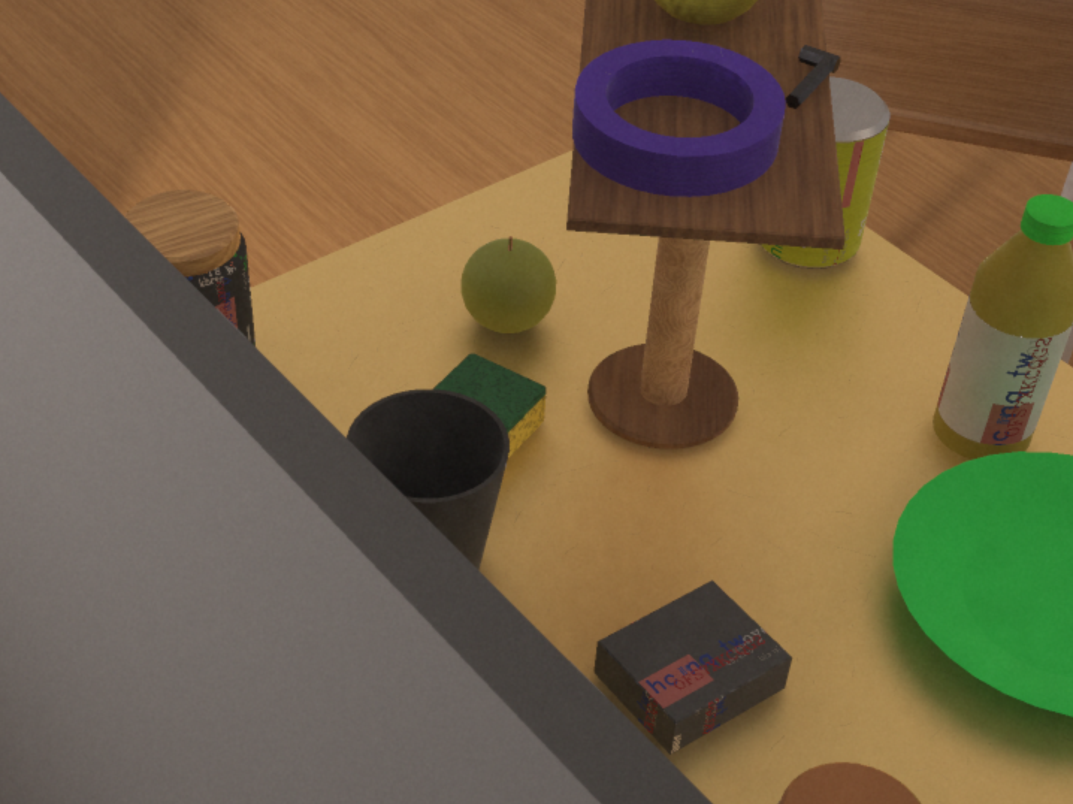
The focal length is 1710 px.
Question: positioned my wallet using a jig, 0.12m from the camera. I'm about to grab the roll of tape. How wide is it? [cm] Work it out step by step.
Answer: Distance ~ 86.2 cm
Endpoints: (574, 105), (780, 131)
Span in the image = sqrt((780 - 574)**2 + (131 - 105)**2) = 208 px
Actual span = distance * span in the image / focal length = 86.2 * 208 / 1710 = 10.5 cm
